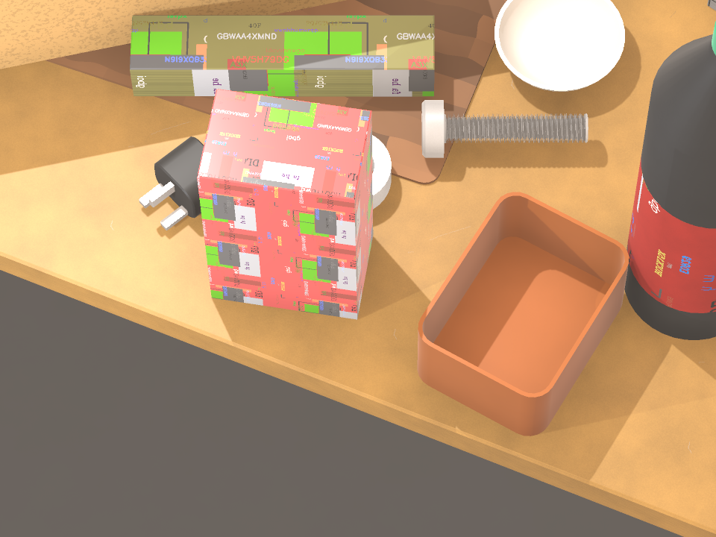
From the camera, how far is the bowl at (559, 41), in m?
2.01
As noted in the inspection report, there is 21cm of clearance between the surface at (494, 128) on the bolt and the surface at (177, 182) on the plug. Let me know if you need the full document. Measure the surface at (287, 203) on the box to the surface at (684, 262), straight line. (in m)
0.25
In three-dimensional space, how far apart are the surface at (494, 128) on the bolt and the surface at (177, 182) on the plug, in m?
0.21
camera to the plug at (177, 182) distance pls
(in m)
1.93
